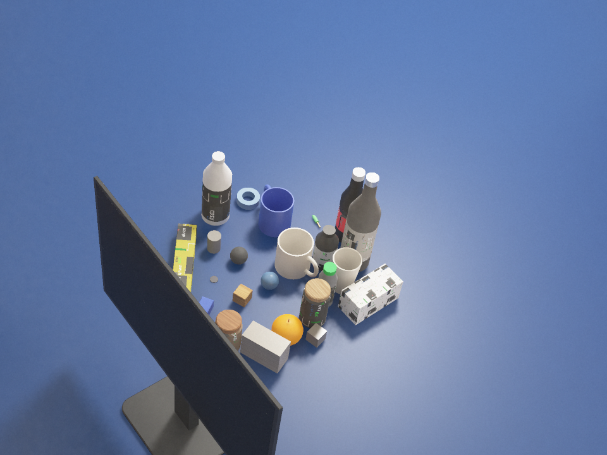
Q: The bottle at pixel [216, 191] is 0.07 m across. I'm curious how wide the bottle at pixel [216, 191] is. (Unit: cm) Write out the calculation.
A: True size ≈ 7.0 cm (from the question)
No estimate is needed, so the answer is 7.0 cm.
